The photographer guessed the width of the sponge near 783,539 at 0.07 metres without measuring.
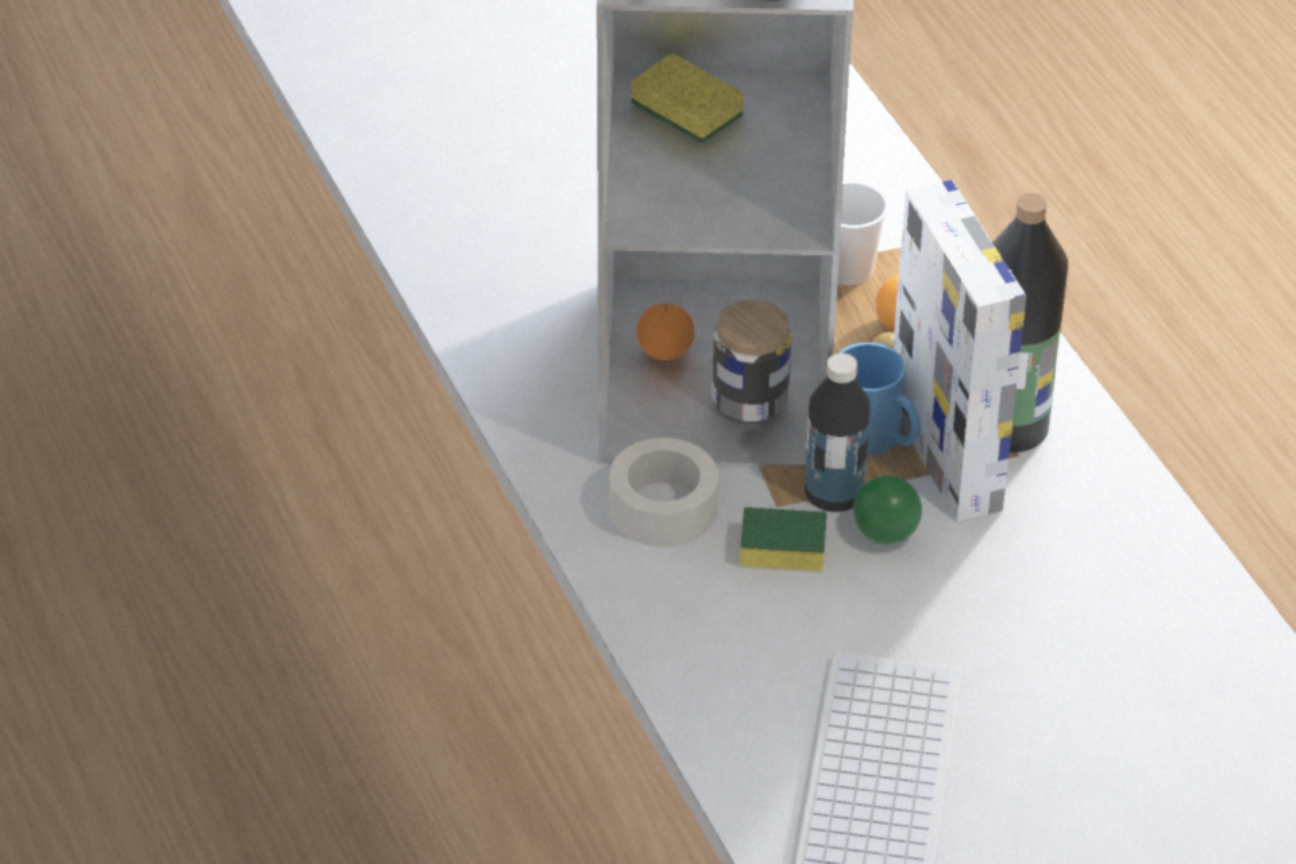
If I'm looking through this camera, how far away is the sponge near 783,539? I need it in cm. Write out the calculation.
Real size: about 8.6 cm
Edges: (741, 536), (824, 541)
Size in the image = sqrt((824 - 741)^2 + (541 - 536)^2) = 83 px
Focal length: about 3510 px
Depth = focal length * real size / size in the image = 3510 * 8.6 / 83 = 363.7 cm
